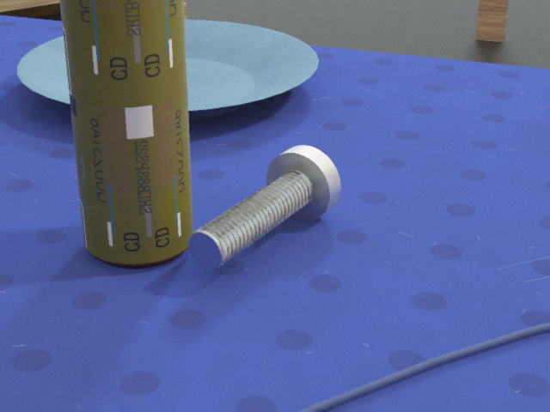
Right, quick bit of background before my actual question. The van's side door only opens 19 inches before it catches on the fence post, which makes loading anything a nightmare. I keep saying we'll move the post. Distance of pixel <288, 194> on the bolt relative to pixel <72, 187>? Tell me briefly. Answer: Straight line: 5.4 inches.
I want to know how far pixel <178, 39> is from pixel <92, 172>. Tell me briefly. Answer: About 2.8 inches apart.
